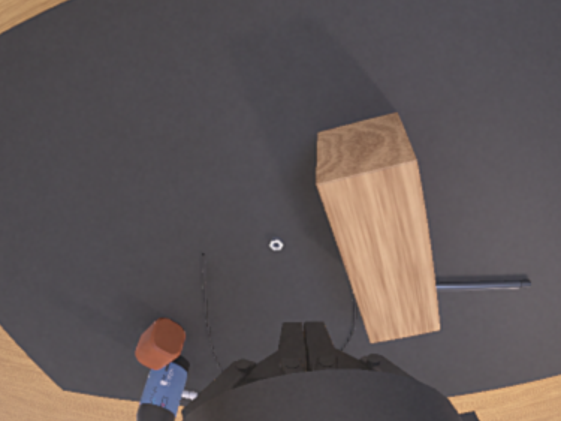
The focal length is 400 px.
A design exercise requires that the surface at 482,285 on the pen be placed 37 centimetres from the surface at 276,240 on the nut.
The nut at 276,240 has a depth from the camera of 32.4 centimetres.
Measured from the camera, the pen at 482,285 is 33.3 centimetres away.
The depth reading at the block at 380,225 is 22.8 centimetres.
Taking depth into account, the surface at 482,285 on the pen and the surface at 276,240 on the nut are 19.5 centimetres apart.
